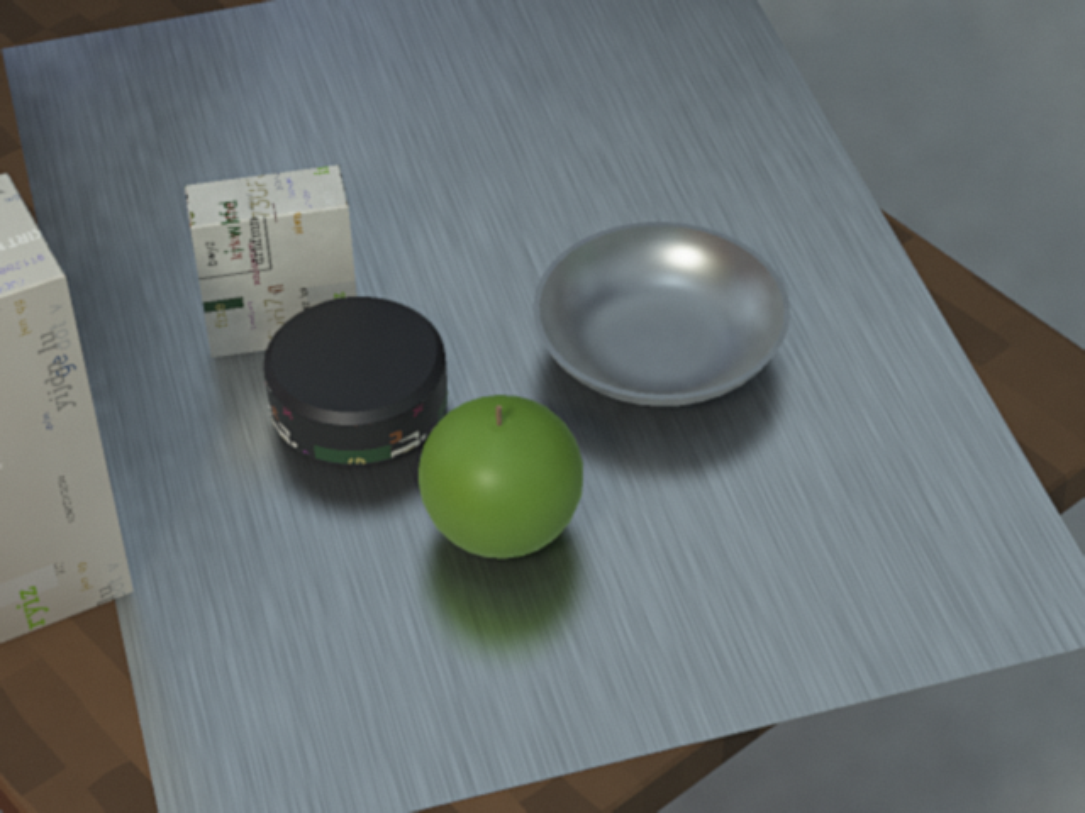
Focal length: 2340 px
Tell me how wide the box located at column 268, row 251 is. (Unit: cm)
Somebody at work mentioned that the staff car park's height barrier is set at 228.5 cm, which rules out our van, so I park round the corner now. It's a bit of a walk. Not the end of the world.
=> 7.2
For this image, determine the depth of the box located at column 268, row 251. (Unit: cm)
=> 109.7
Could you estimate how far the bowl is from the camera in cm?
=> 115.2
